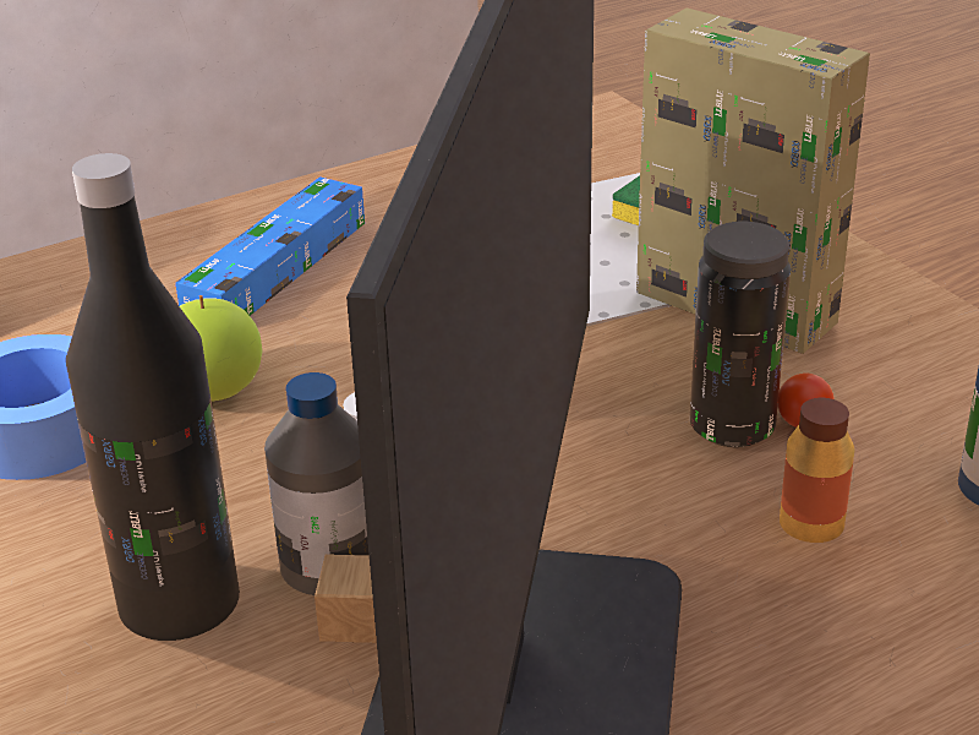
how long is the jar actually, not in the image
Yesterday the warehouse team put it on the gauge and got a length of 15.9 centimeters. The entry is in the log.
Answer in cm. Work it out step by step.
Real size = 15.9 cm (your figure)
There's nothing to calculate: the length is 15.9 cm.
